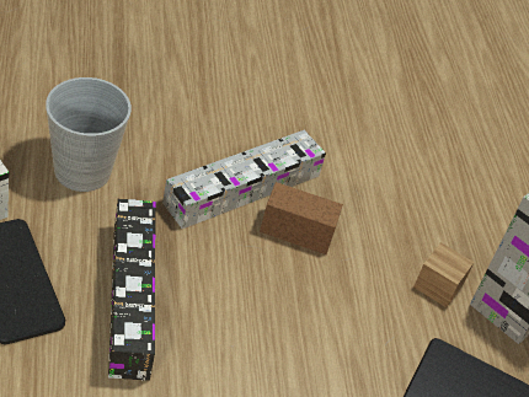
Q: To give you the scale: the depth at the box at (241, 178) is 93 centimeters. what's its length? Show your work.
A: Distance ≈ 93.0 cm, as given
Edges: (167, 207), (320, 148)
Size in pixels = sqrt((320 - 167)^2 + (207 - 148)^2) = 164 px
Focal length ≈ 1080 px
Actual size = distance * size in pixels / focal length = 93.0 * 164 / 1080 = 14.1 cm
